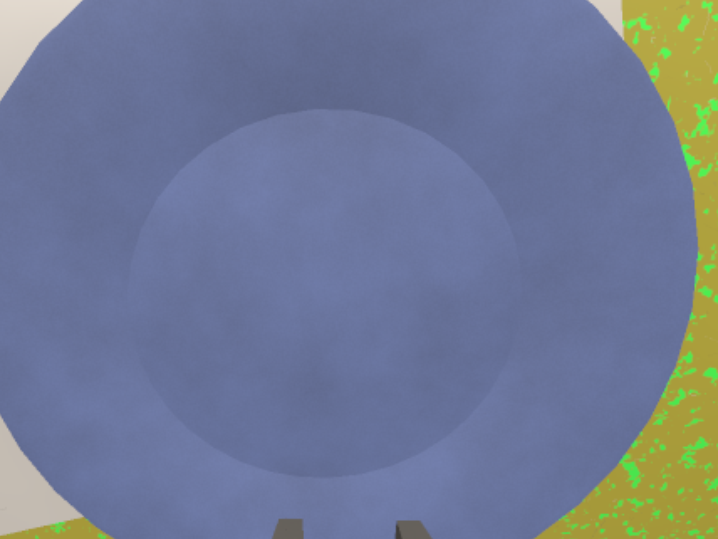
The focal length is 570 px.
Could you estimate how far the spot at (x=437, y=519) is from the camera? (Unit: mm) 250 millimetres.
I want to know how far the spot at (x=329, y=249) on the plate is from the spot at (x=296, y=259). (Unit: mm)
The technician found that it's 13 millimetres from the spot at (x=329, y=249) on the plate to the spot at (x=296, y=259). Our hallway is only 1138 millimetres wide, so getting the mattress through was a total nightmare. 13 millimetres.
